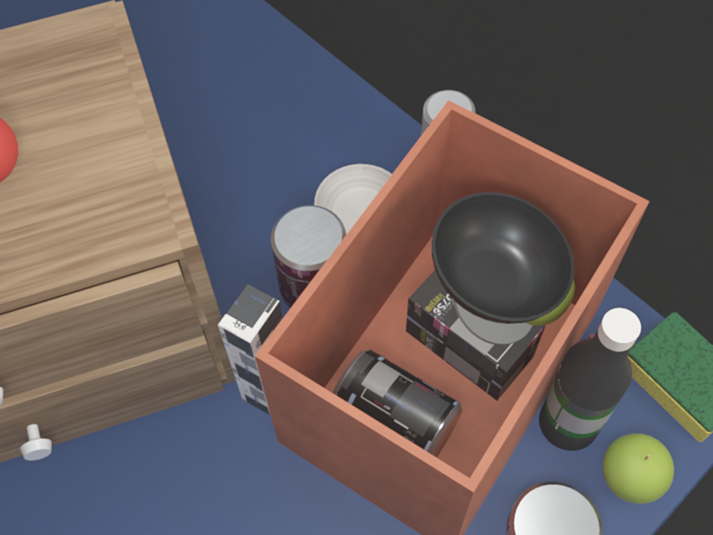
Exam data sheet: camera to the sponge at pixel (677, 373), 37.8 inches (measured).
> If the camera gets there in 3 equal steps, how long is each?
12.6 inches
